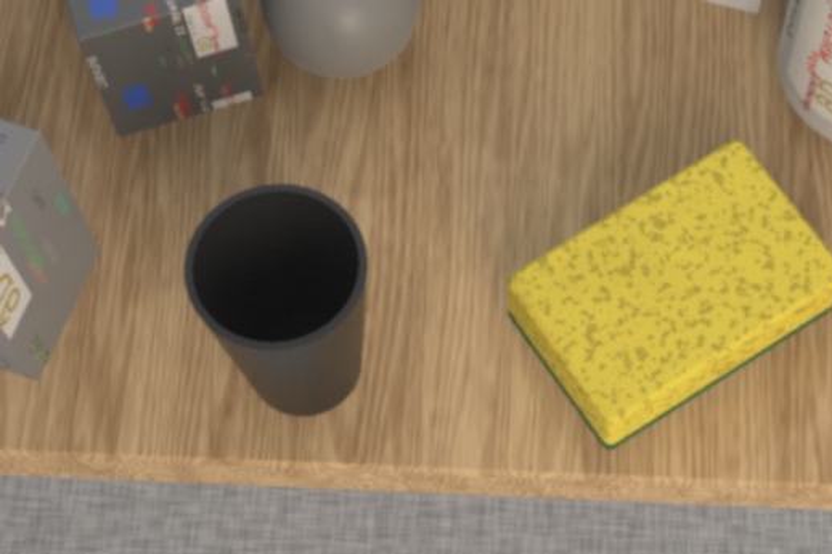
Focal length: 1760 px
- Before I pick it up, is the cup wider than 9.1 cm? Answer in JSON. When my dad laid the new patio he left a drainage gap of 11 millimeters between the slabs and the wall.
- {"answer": false}
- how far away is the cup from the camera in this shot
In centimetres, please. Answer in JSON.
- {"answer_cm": 70.2}
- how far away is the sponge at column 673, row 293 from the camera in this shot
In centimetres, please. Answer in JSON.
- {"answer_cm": 69}
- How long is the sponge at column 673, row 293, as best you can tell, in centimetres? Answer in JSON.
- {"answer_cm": 11.7}
